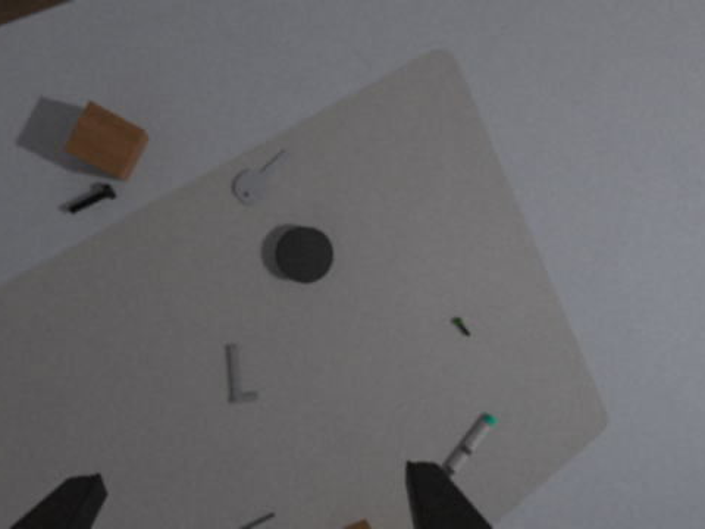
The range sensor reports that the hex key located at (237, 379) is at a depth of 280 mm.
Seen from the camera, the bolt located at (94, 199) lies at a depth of 242 mm.
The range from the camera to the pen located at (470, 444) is 343 mm.
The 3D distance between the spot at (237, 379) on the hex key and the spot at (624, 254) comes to 328 mm.
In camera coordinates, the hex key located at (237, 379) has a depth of 280 mm.
